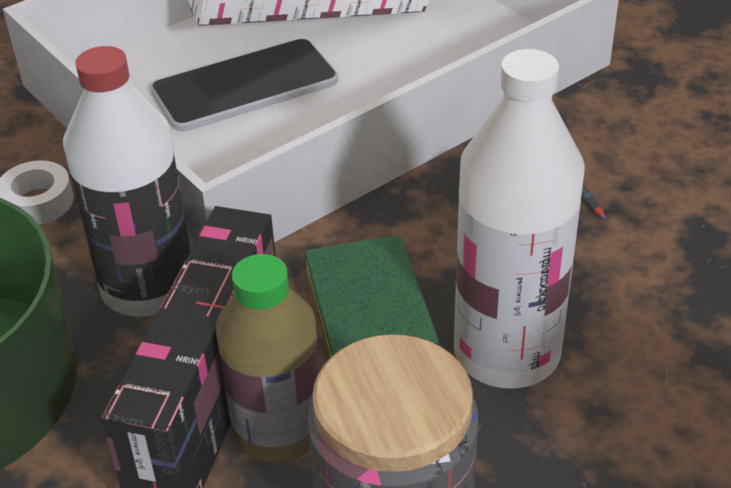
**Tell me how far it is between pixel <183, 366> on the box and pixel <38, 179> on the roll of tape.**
0.31 meters.

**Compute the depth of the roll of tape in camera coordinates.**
0.907 meters.

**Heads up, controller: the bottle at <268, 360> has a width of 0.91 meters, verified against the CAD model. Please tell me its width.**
I think there's been a mix-up: it looks like 0.055 meters, not 0.91 meters.

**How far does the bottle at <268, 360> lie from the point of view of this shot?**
0.656 meters.

